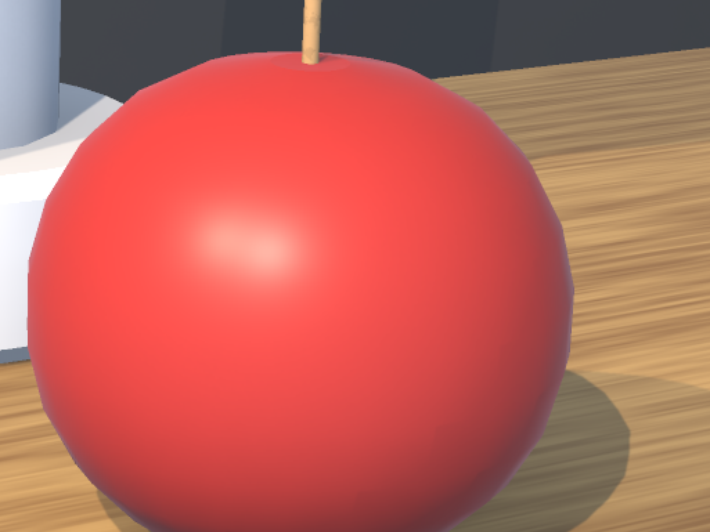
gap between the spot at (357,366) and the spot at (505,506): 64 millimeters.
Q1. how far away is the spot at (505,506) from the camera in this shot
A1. approx. 405 millimeters

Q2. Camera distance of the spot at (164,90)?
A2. approx. 370 millimeters

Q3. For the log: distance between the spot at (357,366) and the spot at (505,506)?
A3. 64 millimeters

